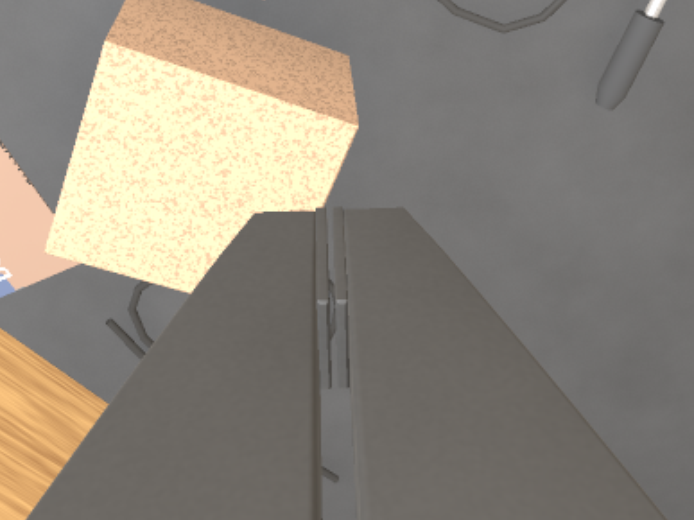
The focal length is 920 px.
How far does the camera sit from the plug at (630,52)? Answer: 355 mm.
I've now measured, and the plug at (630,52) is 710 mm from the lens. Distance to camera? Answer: 710 mm.
